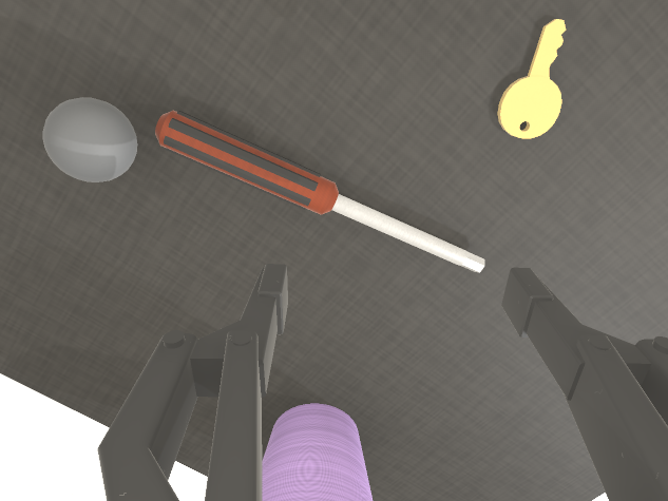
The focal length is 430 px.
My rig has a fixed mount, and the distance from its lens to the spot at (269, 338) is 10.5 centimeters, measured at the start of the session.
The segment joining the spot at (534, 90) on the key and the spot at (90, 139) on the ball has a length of 16.7 centimeters.
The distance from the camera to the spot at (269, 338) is 10.5 centimeters.
